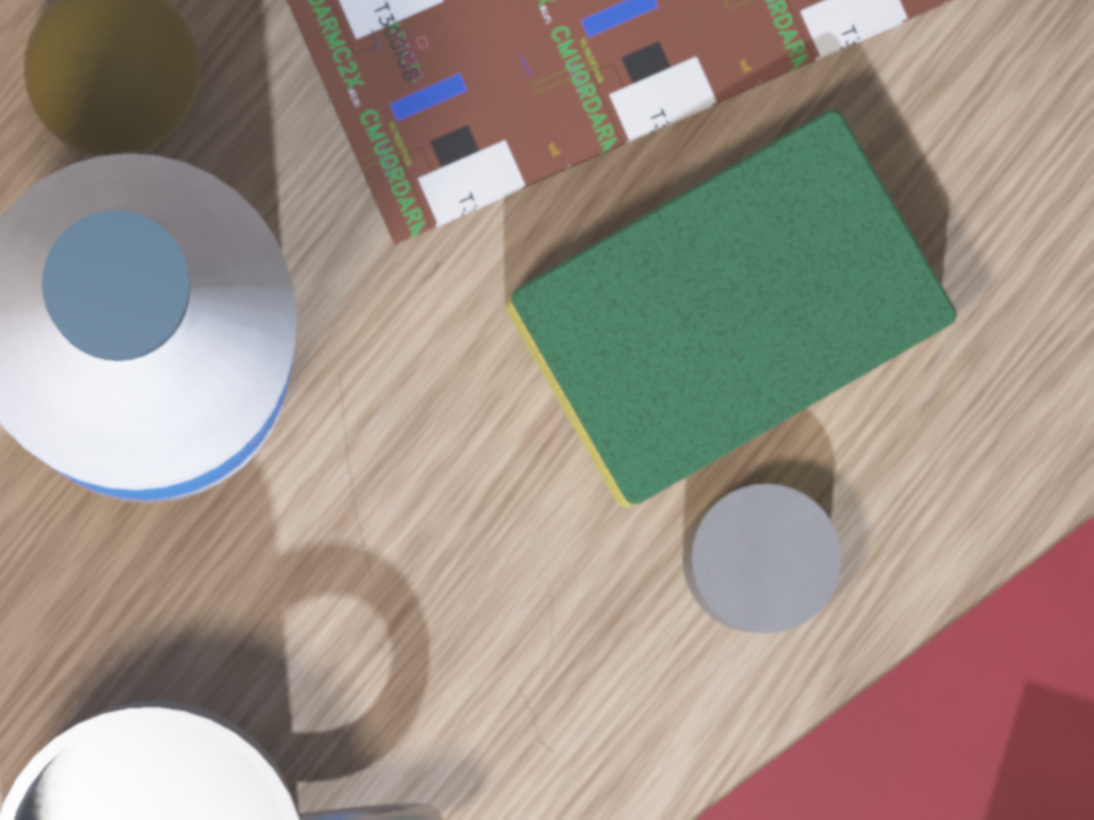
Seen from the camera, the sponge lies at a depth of 1187 mm.
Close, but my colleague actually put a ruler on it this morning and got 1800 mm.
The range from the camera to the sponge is 1800 mm.
